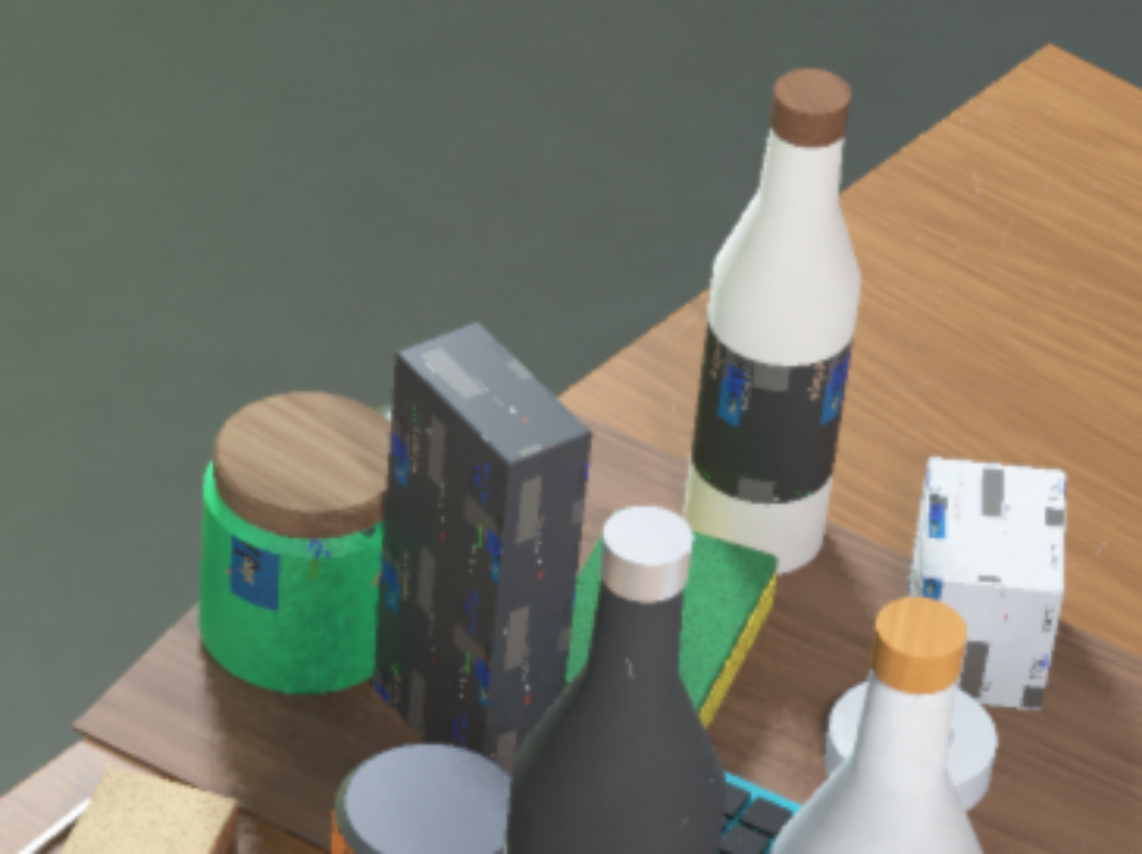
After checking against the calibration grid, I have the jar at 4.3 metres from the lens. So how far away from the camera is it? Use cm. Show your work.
Depth = 430.0 cm (your figure)
So the depth is 430.0 cm.
